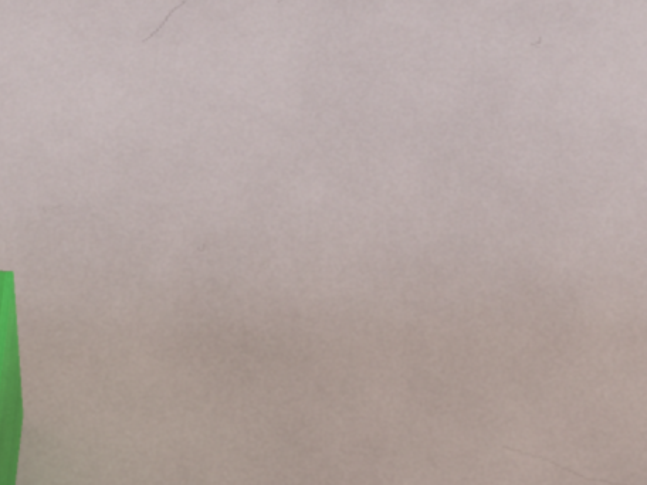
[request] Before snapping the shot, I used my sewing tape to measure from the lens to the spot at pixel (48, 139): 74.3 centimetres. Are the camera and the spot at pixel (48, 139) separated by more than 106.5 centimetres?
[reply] No
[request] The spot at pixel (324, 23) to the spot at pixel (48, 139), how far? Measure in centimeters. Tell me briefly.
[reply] It comes to 6.6 centimetres.
